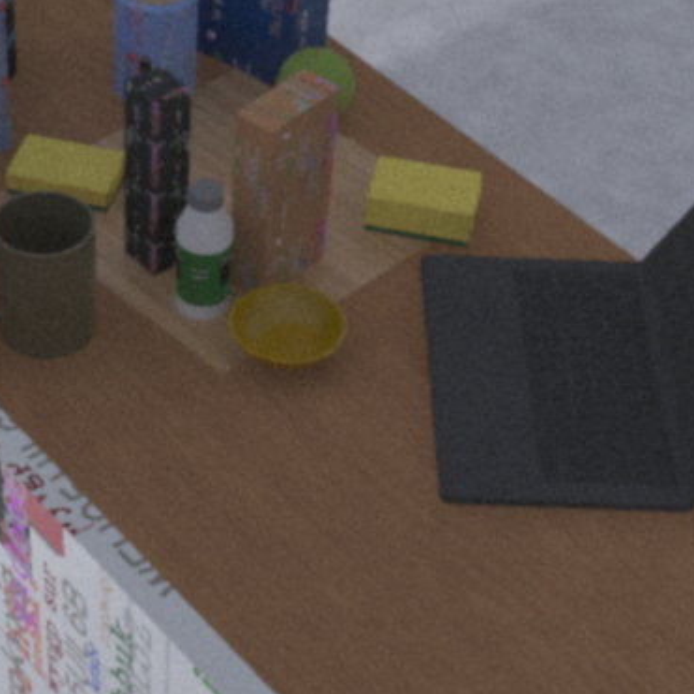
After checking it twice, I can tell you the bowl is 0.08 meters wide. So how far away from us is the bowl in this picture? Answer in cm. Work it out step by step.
Real size = 8.0 cm (from the question)
Edges: (231, 326), (347, 326)
Size in the image = 347 − 231 = 116 px
Focal length ≈ 1930 px
Depth = focal length × real size ÷ size in the image = 1930 × 8.0 ÷ 116 = 133.1 cm
